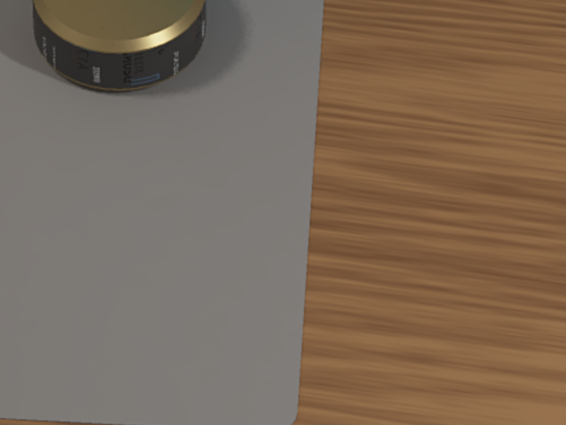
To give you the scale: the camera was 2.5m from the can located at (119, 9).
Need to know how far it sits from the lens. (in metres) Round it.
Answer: 2.5m
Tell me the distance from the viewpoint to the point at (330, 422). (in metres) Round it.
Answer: 2.4m
